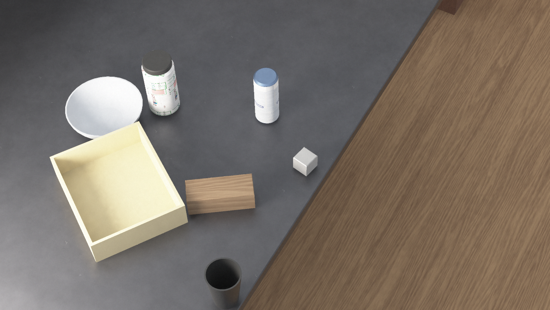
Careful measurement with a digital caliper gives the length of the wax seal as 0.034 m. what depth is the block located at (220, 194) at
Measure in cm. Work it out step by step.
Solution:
Actual size ≈ 13.7 cm
Opposite edges: (186, 197), (253, 190)
Size in the image = sqrt((253 - 186)^2 + (197 - 190)^2) = 67 px
Focal length ≈ 900 px
Depth = focal length * actual size / size in the image = 900 * 13.7 / 67 = 184.0 cm
